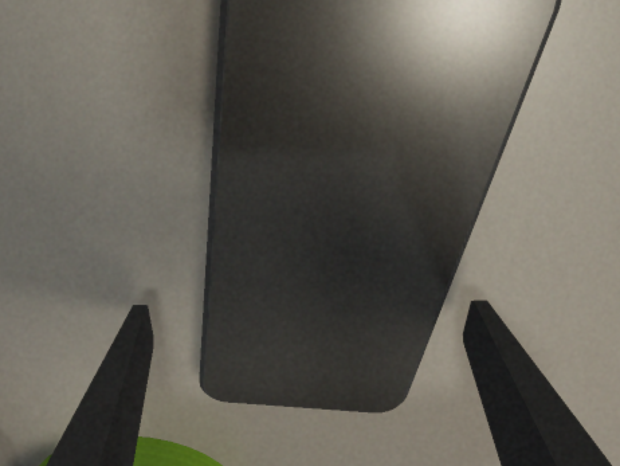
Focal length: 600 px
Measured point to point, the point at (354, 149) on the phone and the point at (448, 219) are 1.3 inches apart.
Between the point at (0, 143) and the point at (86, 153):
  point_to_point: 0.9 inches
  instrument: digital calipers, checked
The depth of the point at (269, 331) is 7.5 inches.
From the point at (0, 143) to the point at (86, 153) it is 0.9 inches.
